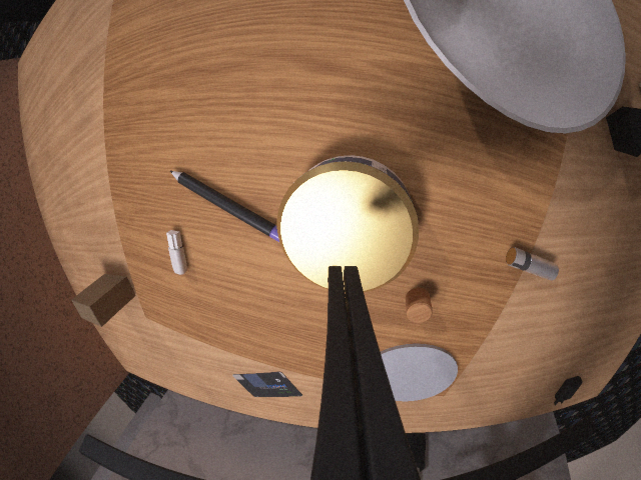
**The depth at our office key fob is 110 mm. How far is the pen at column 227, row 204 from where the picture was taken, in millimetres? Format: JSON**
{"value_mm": 187}

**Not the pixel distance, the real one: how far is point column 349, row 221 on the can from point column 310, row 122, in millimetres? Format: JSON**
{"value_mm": 70}

